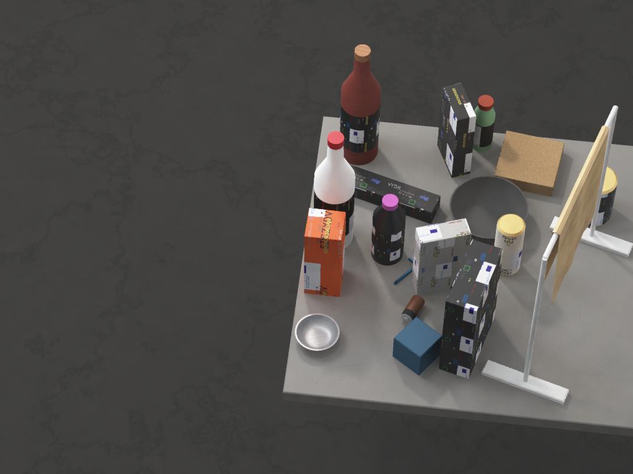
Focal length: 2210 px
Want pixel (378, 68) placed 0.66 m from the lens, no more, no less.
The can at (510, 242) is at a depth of 4.09 m.
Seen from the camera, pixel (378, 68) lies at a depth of 5.38 m.
